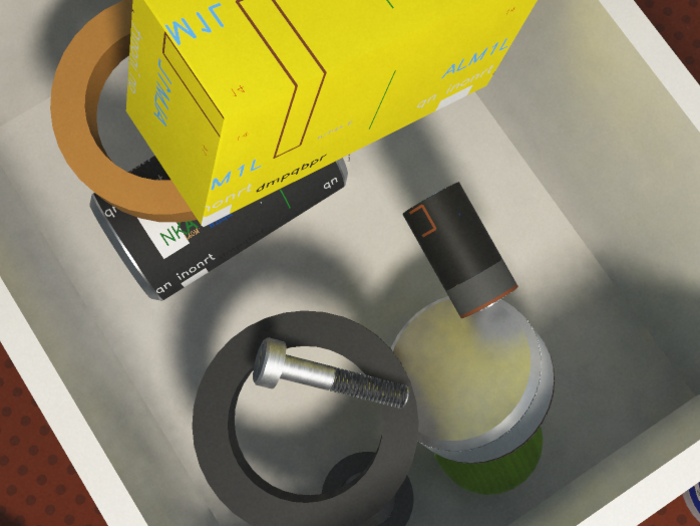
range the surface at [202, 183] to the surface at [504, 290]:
17 cm
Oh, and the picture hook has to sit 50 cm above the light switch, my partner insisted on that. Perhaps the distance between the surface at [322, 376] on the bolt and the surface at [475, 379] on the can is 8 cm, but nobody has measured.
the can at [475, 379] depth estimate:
55 cm
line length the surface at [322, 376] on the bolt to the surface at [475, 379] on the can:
9 cm
